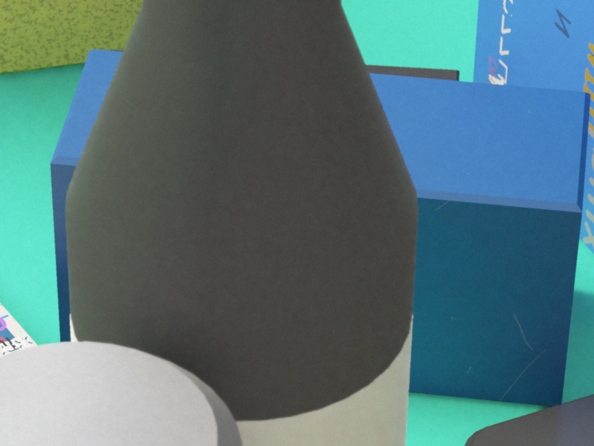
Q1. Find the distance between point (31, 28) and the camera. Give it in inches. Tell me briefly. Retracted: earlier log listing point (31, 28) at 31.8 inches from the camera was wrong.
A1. About 27.2 inches from the camera.

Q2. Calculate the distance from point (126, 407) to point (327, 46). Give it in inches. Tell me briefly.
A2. 2.6 inches or so.

